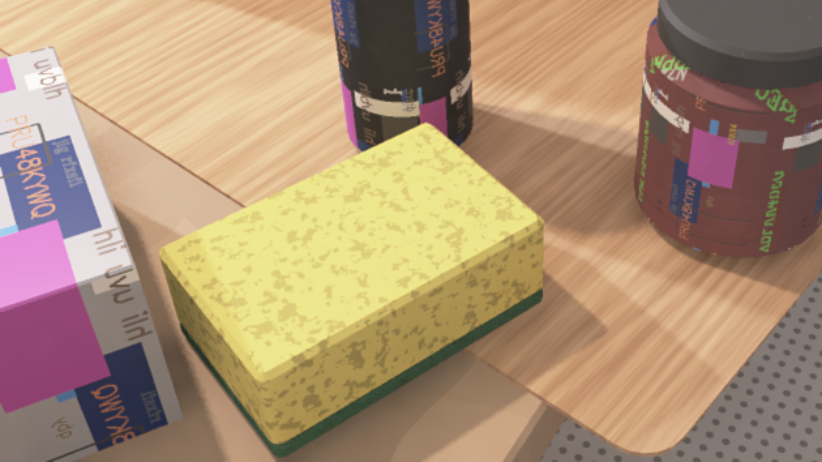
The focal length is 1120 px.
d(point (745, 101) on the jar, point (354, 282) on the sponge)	5.5 inches
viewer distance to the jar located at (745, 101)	14.6 inches
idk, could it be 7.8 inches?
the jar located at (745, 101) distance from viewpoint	14.6 inches
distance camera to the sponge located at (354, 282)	14 inches
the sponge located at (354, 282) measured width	3.1 inches
